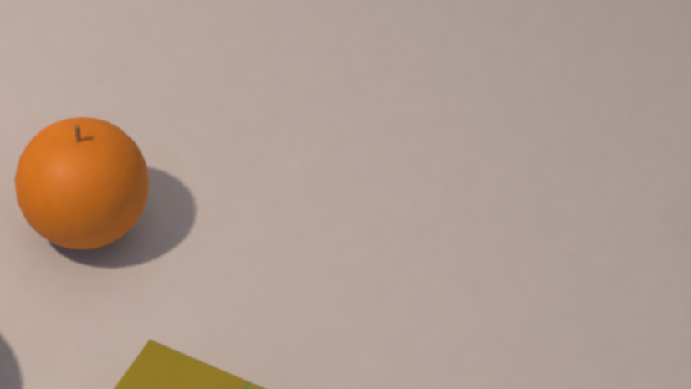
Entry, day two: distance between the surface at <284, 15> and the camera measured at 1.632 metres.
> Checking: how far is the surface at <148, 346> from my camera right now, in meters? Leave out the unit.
1.376
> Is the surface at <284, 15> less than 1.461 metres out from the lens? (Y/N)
N
